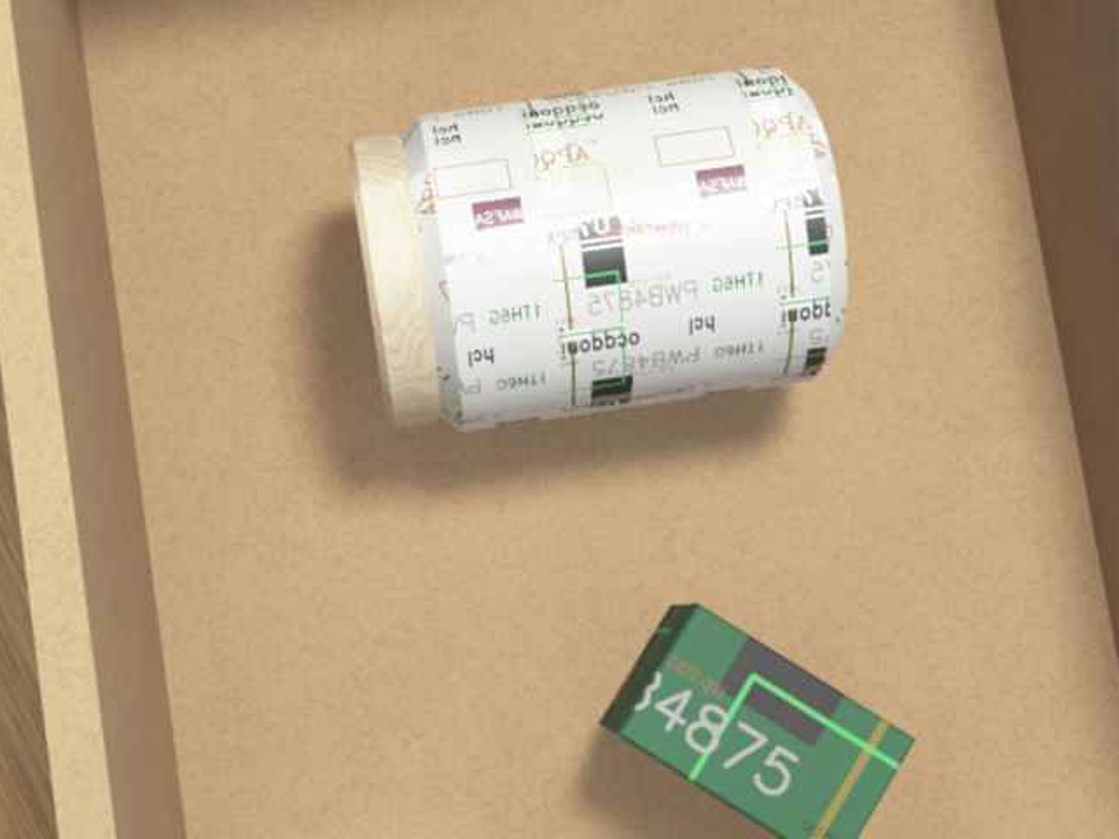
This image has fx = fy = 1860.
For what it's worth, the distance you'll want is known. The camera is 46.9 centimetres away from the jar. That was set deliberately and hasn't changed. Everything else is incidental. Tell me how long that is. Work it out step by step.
Depth = 46.9 cm (given)
Endpoints: (368, 284), (842, 215)
Apparent size = sqrt((842 - 368)^2 + (284 - 215)^2) = 479 px
Real size = depth * apparent size / focal length = 46.9 * 479 / 1860 = 12.1 cm
